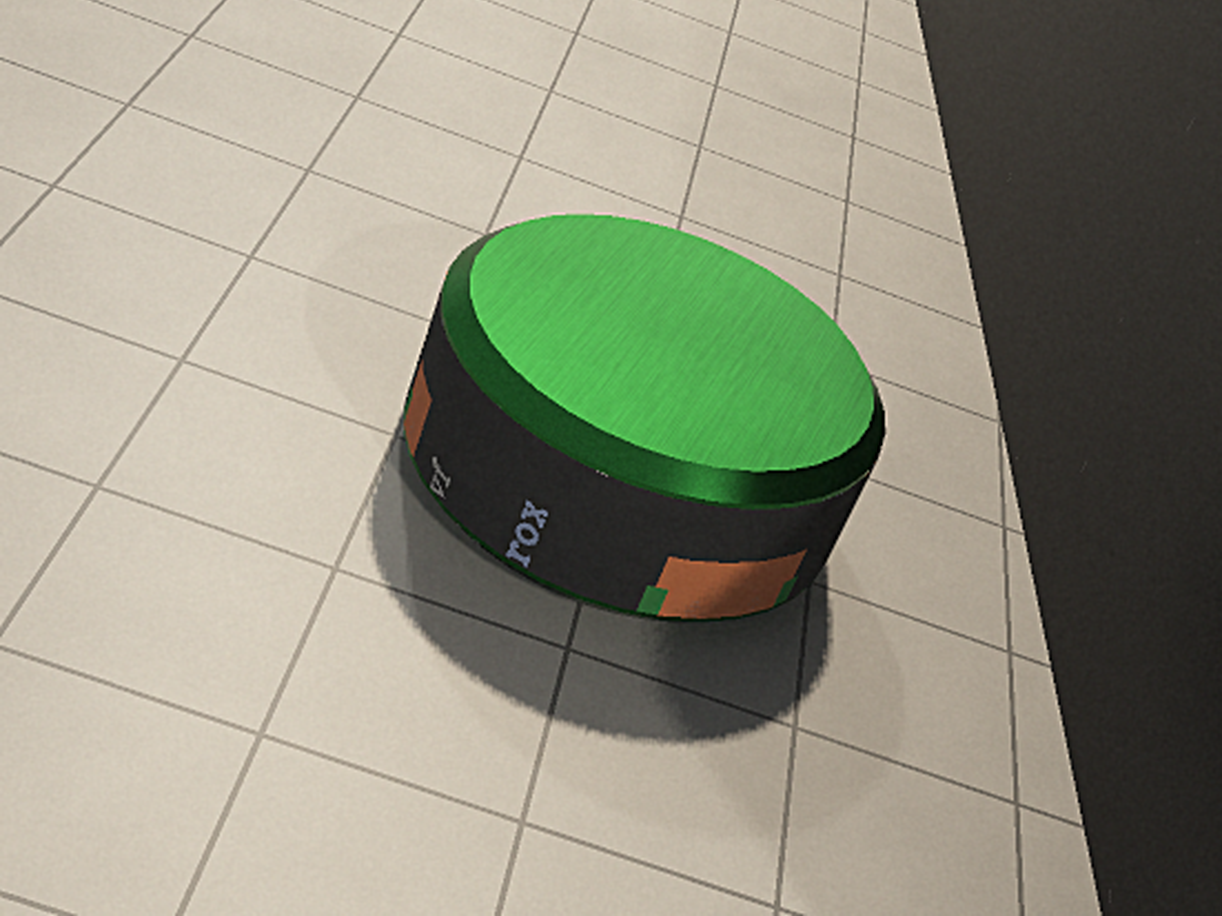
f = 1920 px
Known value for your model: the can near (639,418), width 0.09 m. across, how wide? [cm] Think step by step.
True size ≈ 9.0 cm (your figure)
Answer: 9.0 cm
